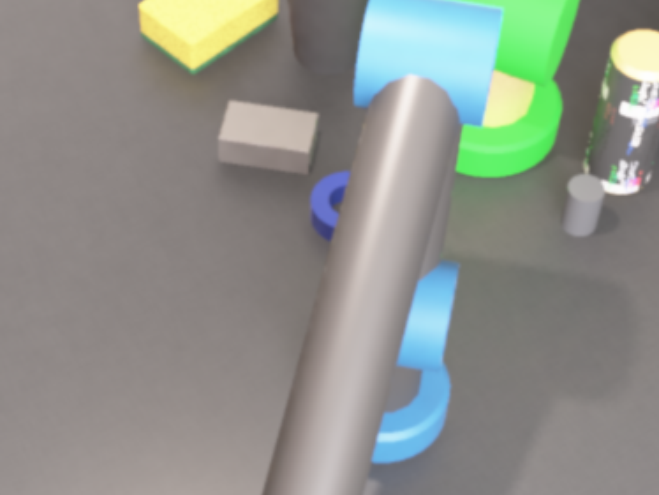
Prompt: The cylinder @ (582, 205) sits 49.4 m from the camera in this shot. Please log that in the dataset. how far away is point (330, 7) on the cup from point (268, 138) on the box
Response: 4.6 inches or so.

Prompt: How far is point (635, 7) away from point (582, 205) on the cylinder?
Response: Looks like 10.9 inches.

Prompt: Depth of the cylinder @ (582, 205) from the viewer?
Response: That 49.4 m doesn't fit this picture. I'd estimate 49.4 inches.

